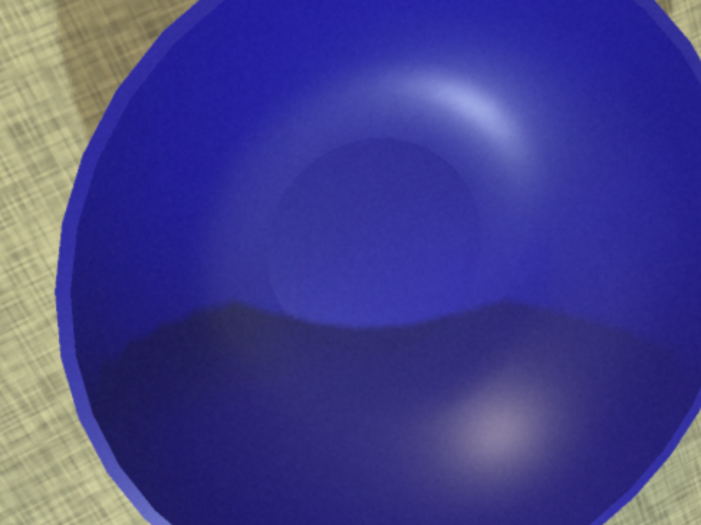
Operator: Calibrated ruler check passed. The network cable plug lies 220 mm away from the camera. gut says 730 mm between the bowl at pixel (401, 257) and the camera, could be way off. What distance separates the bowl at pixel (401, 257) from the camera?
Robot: 208 mm
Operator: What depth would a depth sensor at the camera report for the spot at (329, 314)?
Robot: 207 mm
